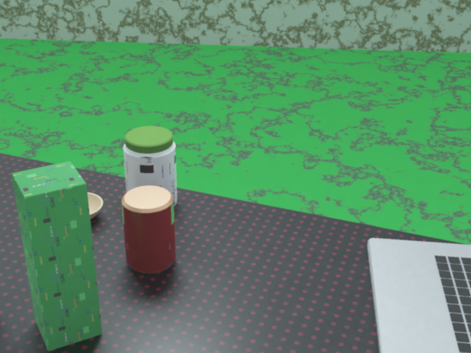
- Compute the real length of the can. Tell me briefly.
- Roughly 0.126 meters at its longest.
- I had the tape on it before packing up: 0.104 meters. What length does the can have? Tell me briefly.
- 0.104 meters, as you mentioned.
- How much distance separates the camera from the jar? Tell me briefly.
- 0.898 meters.
